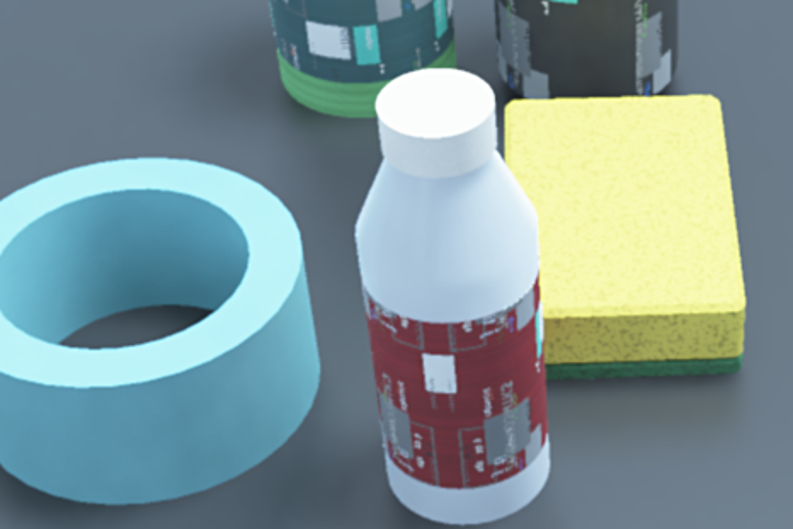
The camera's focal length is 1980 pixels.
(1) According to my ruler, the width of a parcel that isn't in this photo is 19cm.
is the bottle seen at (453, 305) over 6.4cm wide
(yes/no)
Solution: no
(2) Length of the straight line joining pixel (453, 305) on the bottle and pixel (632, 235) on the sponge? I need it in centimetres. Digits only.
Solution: 12.4
